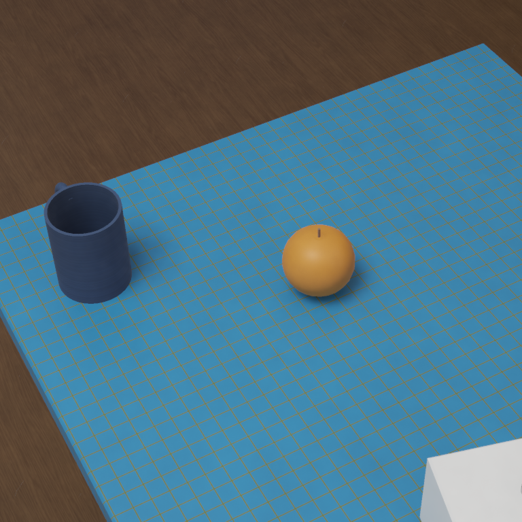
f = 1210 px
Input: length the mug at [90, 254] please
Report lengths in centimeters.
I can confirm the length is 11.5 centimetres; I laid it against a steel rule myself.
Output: 11.5 centimetres
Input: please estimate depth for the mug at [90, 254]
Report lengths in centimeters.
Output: 110.8 centimetres
